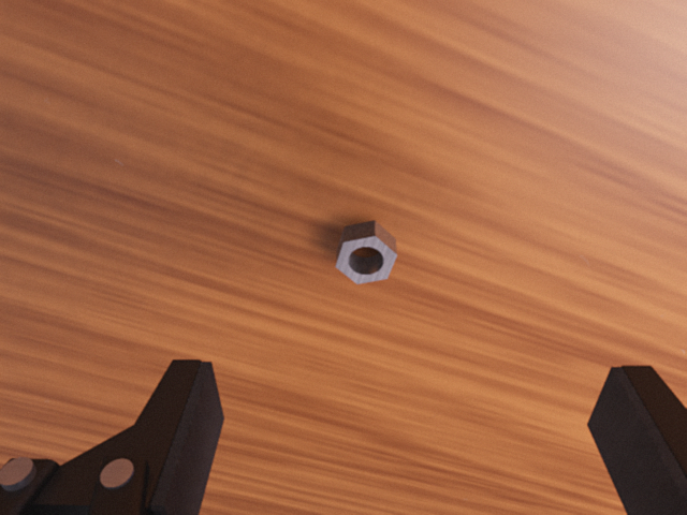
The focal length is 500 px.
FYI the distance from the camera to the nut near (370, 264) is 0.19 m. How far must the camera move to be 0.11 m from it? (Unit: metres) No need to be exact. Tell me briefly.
That comes to 0.08 m.
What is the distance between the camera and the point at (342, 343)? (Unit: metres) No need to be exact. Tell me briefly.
The camera is 0.22 m from the point at (342, 343).
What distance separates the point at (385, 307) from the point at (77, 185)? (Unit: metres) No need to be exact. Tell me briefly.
0.13 m
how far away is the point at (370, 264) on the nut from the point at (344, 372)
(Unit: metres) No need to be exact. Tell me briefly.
It comes to 0.07 m.
